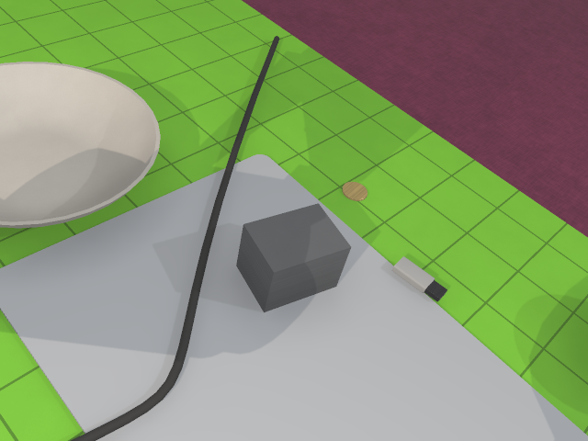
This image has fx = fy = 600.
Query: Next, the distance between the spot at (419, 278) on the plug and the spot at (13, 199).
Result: approx. 0.298 m
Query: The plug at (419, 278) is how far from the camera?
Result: approx. 0.437 m
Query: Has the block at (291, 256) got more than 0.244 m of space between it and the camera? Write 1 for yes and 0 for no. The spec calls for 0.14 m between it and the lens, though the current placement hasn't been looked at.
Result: 1
